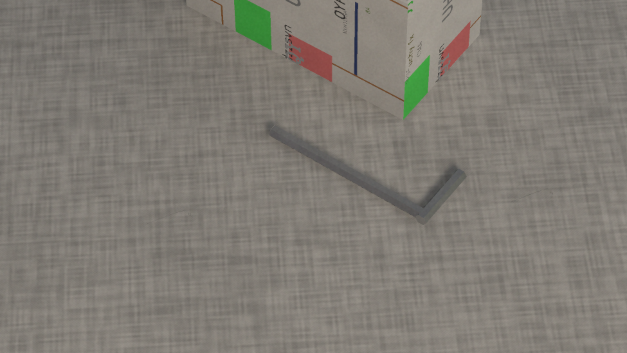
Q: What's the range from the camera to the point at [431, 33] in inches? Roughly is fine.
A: 34
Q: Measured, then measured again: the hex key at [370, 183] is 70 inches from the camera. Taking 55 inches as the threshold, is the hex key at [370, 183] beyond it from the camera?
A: Yes.
